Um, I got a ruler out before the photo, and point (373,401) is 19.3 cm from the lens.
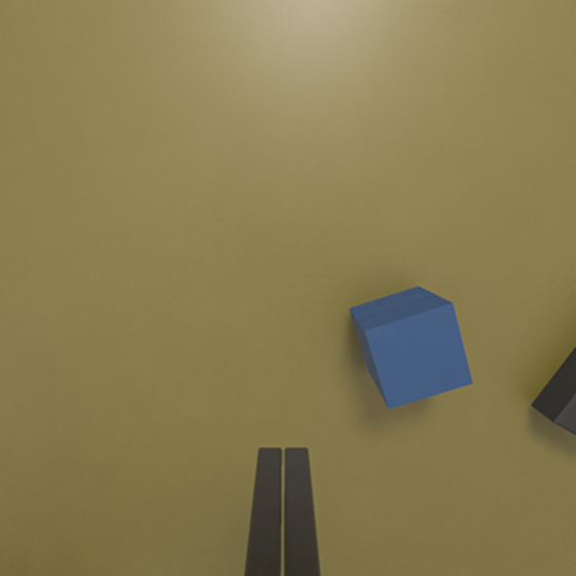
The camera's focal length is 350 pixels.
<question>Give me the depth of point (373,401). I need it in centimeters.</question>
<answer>Depth: 19.3 cm.</answer>
